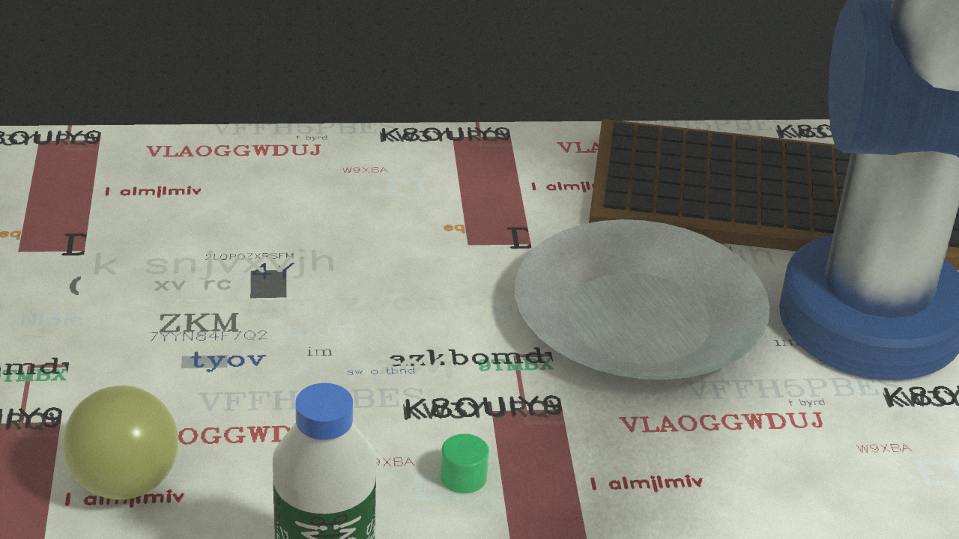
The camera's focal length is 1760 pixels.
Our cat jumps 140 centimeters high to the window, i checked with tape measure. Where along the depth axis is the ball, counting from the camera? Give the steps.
Real span ≈ 6.5 cm
Opposite edges: (62, 442), (177, 442)
Apparent span = 177 - 62 = 115 px
Distance = focal length · real span / apparent span = 1760 · 6.5 / 115 = 99.5 cm
